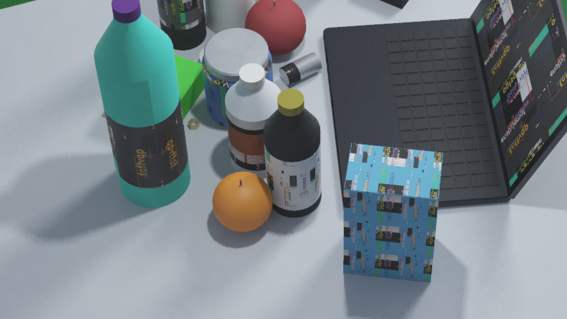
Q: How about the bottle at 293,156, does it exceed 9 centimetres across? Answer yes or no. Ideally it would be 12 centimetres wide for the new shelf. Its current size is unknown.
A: No
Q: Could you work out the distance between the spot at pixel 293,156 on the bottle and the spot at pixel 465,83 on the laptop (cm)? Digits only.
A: 32
